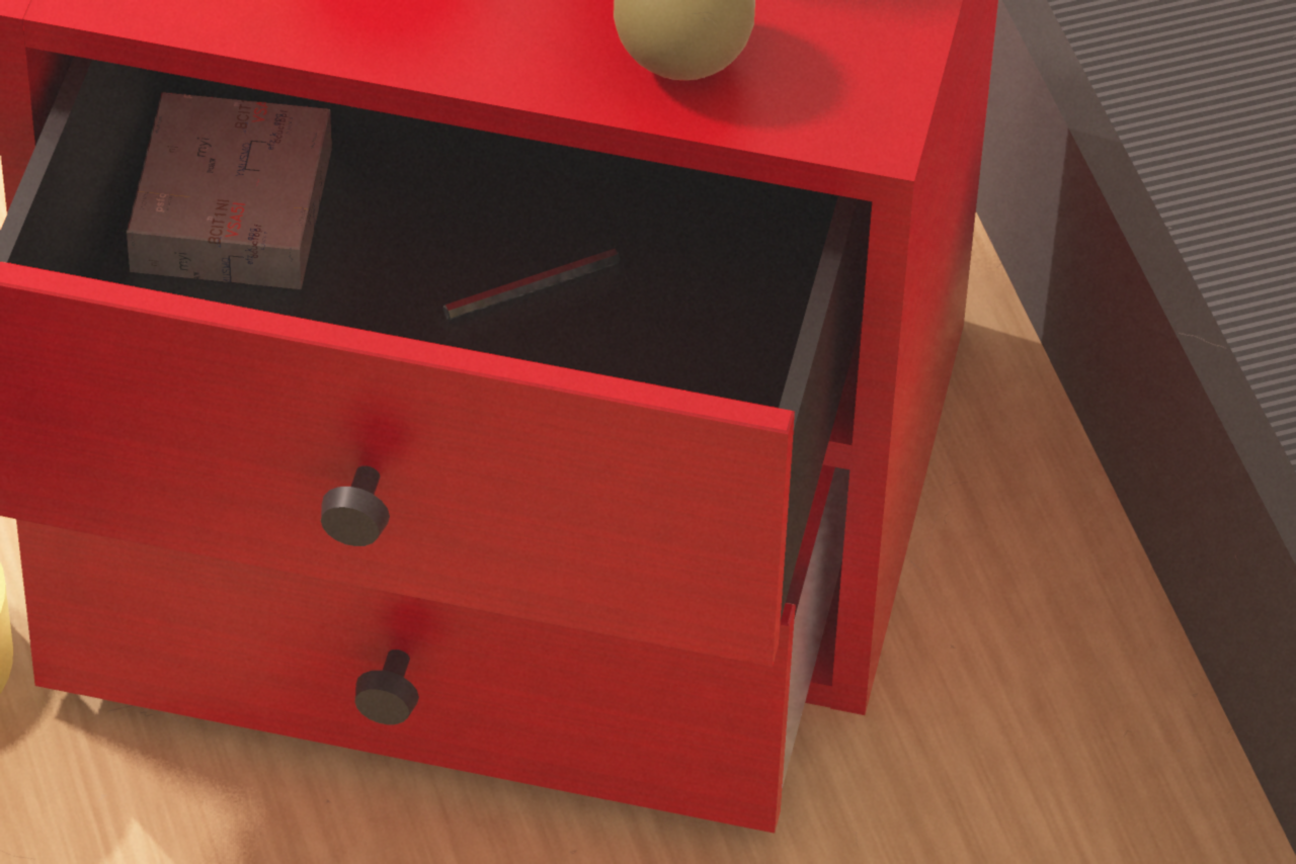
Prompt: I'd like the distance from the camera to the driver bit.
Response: 218 centimetres.

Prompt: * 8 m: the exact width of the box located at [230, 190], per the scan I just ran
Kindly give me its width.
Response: Roughly 8 centimetres. The 8 m figure must have the wrong number or unit.

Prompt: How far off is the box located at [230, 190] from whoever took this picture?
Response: 218 centimetres.

